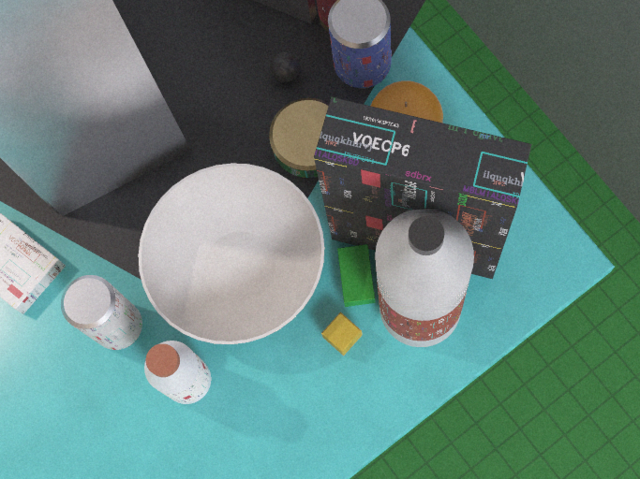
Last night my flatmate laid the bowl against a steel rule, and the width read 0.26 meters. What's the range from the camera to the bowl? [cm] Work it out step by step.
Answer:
Real size: about 26.0 cm (from the question)
Edge pixels: (139, 254), (323, 254)
Size in pixels = 323 - 139 = 184 px
Focal length: about 1190 px
Depth = focal length * real size / size in pixels = 1190 * 26.0 / 184 = 168.2 cm
